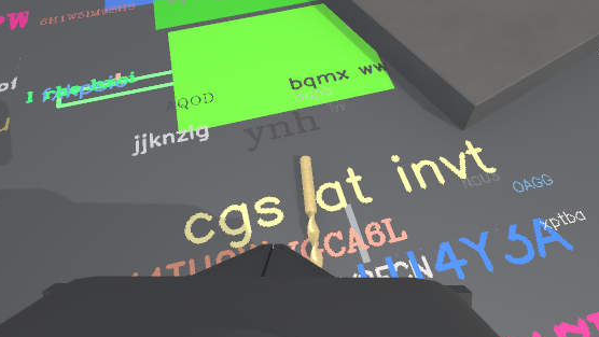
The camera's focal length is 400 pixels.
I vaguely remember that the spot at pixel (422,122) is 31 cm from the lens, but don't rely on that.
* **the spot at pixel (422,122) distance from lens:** 22.6 cm
